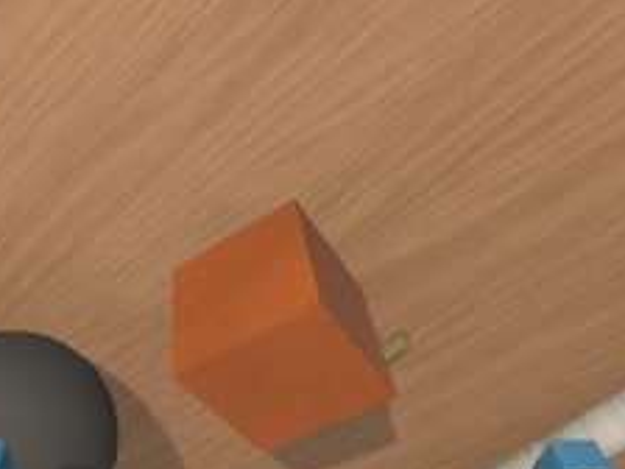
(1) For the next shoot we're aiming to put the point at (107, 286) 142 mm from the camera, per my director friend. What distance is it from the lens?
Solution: approx. 175 mm
